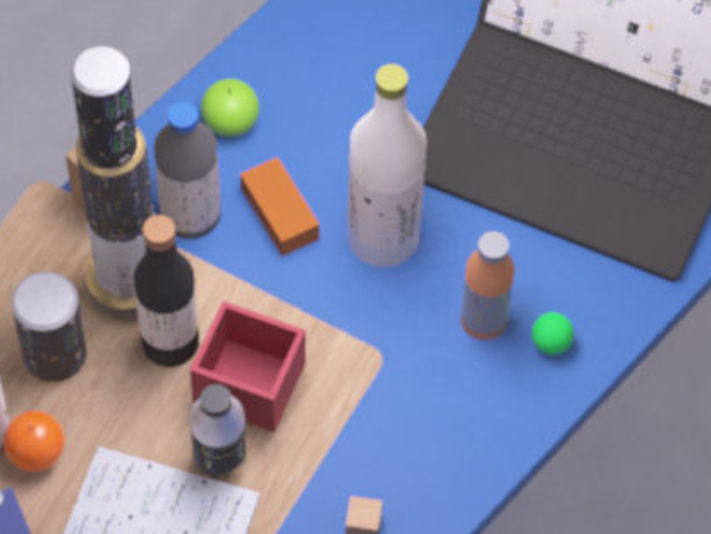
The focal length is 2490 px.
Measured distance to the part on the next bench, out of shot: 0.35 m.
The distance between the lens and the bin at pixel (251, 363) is 2.56 m.
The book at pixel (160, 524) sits 2.46 m from the camera.
